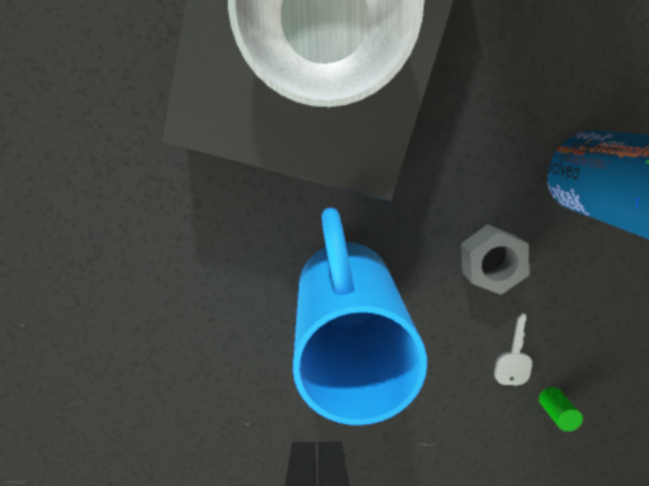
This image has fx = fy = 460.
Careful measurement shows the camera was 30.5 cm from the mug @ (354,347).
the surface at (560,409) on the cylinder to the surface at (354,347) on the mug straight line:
16.3 cm
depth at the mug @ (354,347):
30.5 cm
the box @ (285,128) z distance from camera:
24.9 cm
